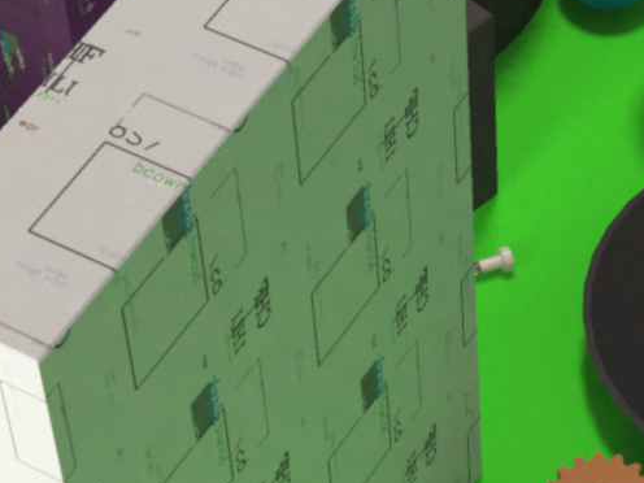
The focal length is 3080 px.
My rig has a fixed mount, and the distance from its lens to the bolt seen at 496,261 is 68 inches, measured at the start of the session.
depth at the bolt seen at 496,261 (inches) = 68
